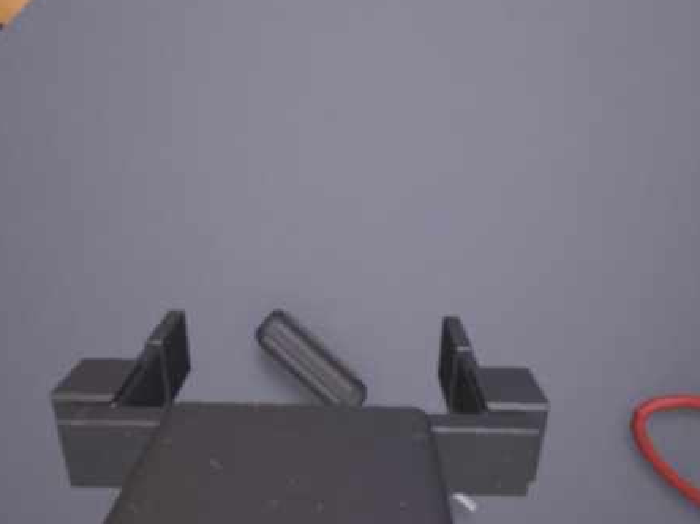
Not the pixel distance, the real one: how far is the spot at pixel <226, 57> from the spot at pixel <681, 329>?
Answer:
roughly 25.9 cm
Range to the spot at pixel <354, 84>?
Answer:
roughly 22.9 cm
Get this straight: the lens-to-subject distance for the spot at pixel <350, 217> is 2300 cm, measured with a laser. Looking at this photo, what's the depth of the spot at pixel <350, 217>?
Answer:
It looks closer to 24.1 cm, so I'd double-check that 2300 cm.
